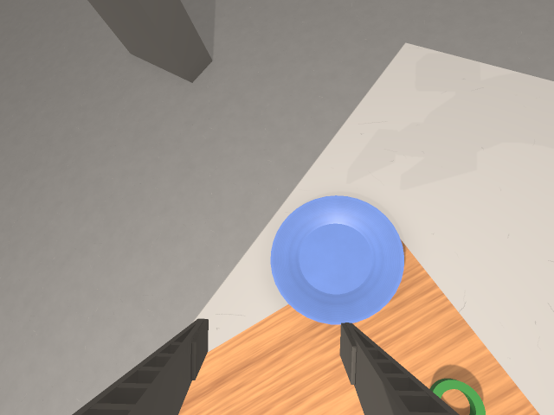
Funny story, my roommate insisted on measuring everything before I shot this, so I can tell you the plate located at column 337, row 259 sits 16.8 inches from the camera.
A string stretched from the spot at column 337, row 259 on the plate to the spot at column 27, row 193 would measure 75.7 inches.
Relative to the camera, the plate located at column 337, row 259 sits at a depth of 16.8 inches.
